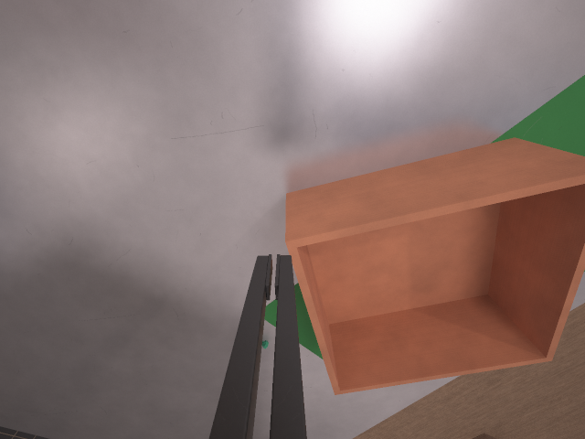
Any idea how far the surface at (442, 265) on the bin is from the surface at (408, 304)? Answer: 68 mm
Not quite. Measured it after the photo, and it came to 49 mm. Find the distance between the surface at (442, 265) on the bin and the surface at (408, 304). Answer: 49 mm
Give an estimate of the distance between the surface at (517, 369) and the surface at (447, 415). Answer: 490 mm
